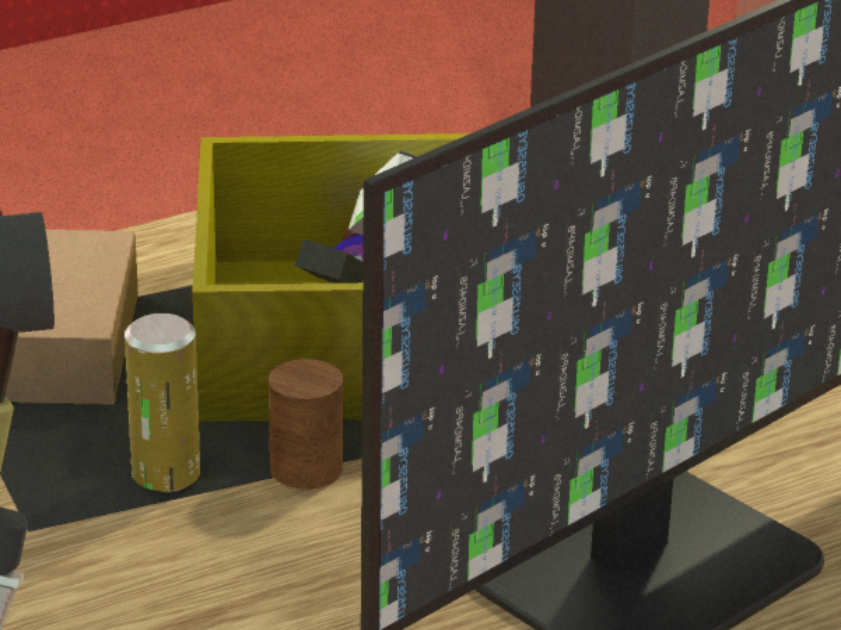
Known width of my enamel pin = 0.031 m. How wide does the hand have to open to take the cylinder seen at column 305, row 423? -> about 0.06 m
